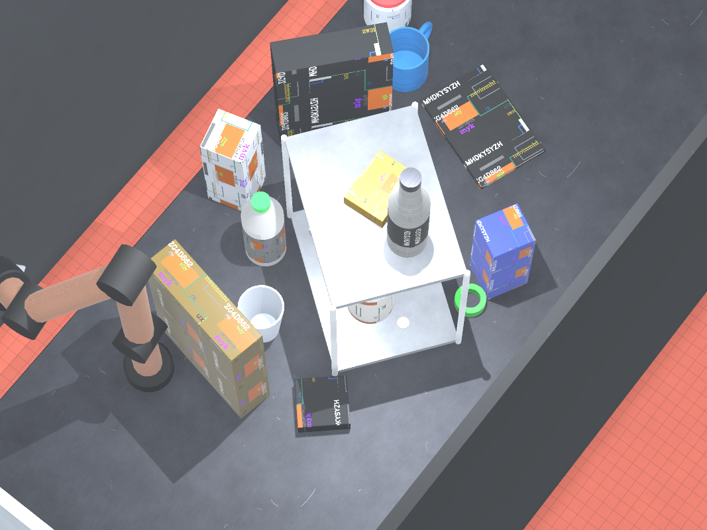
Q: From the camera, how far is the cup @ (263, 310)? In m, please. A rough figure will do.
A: 3.5 m, roughly.
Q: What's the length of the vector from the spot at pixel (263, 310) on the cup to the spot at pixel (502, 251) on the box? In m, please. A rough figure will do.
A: About 0.4 m apart.
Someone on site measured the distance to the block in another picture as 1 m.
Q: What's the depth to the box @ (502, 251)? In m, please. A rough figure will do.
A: Somewhere near 3.4 m.
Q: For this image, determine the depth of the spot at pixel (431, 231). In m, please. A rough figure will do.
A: Looks like 3.3 m.
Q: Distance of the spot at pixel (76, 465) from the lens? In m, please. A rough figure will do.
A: It's about 3.5 m away.
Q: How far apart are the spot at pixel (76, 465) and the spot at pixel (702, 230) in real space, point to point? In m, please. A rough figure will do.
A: I'd say 1.1 m.
